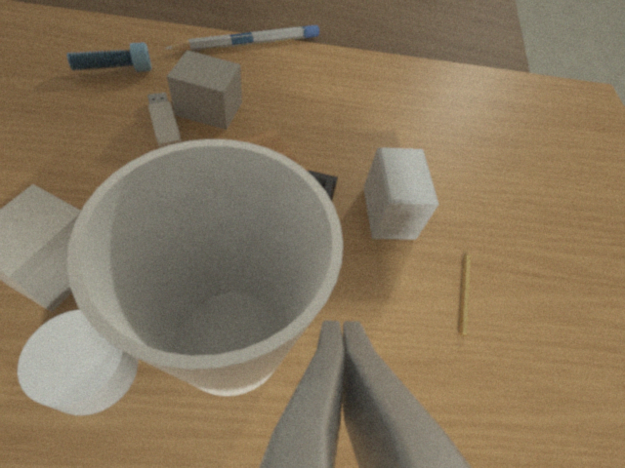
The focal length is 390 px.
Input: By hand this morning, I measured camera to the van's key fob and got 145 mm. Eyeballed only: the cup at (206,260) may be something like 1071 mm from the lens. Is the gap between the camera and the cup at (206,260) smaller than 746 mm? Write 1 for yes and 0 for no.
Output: 1
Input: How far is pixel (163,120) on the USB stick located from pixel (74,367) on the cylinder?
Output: 156 mm
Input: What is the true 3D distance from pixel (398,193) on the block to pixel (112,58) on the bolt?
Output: 218 mm
